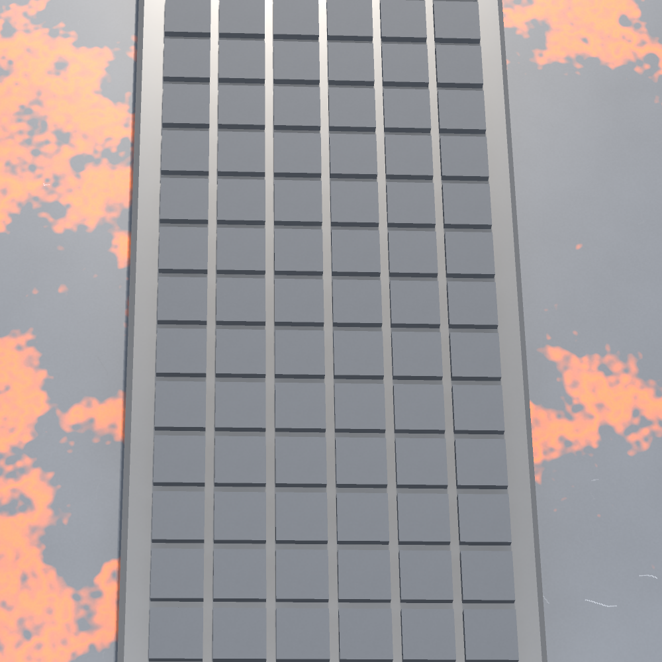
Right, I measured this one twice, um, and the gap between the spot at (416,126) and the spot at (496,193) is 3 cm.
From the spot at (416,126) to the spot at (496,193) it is 3 cm.
